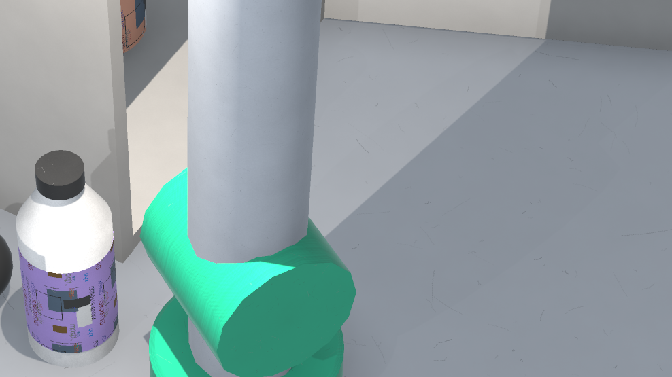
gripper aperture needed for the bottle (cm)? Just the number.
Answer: 6
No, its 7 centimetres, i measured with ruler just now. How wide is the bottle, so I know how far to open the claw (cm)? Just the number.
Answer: 7
